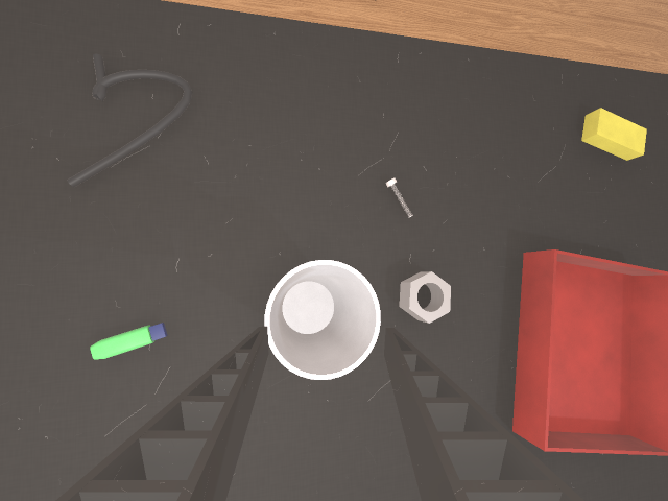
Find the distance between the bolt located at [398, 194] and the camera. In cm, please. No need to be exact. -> It's about 28 cm away.
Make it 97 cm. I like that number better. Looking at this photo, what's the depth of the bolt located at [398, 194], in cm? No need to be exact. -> Its depth is about 28 cm.
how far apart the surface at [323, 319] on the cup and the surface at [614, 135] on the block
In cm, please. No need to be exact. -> roughly 37 cm
